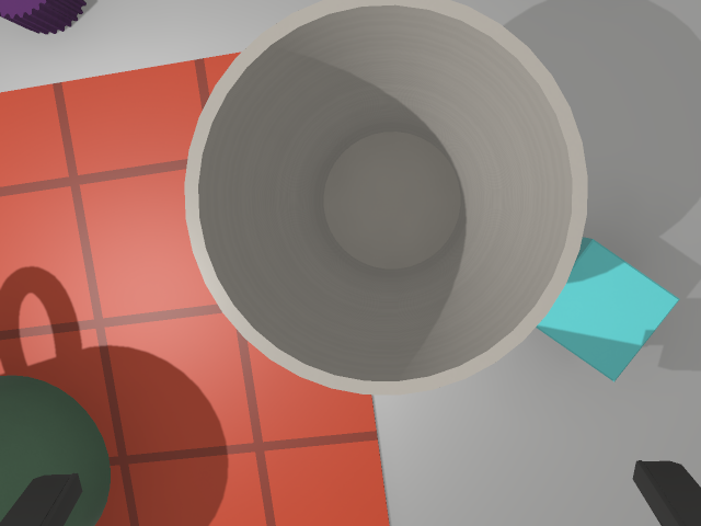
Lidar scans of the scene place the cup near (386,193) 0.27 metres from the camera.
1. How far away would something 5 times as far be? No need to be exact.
1.35 metres.
